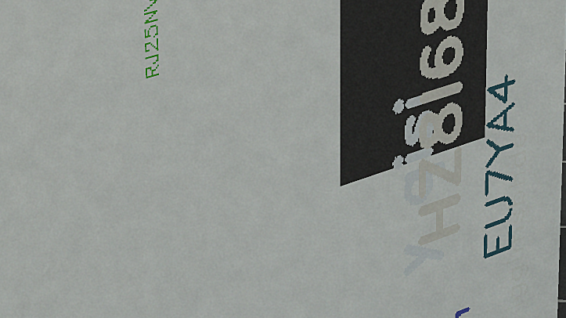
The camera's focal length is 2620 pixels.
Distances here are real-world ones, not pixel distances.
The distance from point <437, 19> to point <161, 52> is 4.6 cm.
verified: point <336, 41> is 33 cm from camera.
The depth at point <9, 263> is 30.5 cm.
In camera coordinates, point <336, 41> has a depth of 33 cm.
